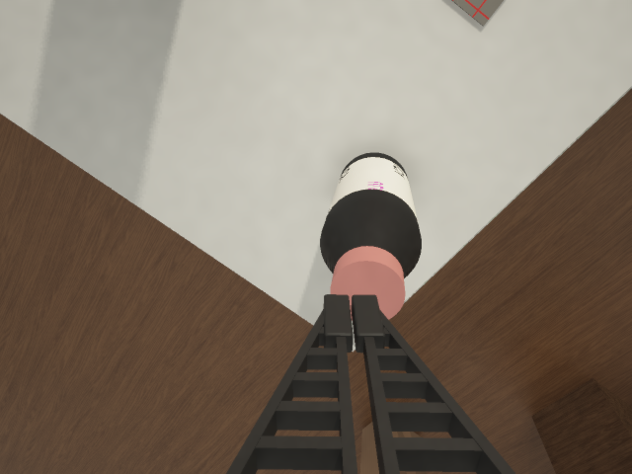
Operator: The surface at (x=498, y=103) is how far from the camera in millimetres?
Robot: 249 millimeters.
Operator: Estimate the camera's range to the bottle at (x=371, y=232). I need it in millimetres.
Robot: 169 millimeters.
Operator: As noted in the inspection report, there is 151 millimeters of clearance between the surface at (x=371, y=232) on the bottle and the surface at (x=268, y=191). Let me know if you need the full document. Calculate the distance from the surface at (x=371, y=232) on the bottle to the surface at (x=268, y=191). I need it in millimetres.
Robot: 151 millimeters.
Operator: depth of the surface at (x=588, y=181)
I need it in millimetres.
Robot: 1018 millimeters.
